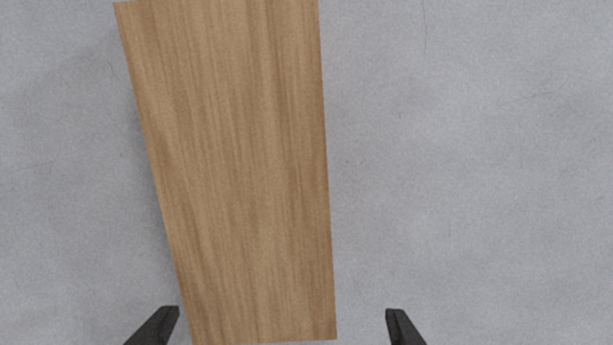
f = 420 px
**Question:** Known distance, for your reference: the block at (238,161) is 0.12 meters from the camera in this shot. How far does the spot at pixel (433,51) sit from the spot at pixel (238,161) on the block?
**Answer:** 0.08 meters

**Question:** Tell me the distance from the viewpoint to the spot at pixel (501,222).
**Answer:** 0.174 meters

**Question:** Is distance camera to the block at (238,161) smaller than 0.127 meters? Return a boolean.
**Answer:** true

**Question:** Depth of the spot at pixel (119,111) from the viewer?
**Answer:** 0.157 meters

